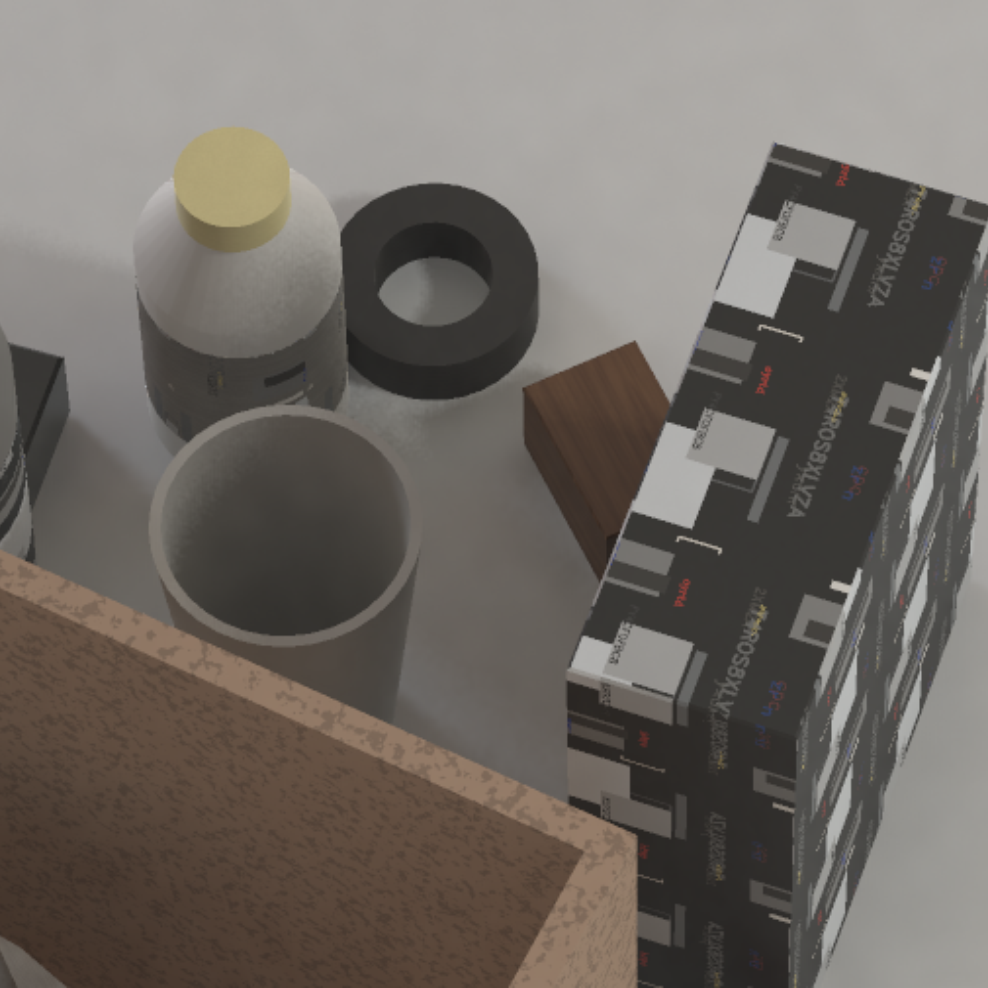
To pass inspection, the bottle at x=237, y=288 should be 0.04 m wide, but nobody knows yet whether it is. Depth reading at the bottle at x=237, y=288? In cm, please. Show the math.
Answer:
True size ≈ 5.3 cm
Opposite edges: (137, 297), (341, 277)
Size in the image = √((341 − 137)² + (297 − 277)²) = 205 px
Focal length ≈ 8990 px
Distance from the camera = focal length × true size ÷ size in the image = 8990 × 5.3 ÷ 205 = 232.4 cm
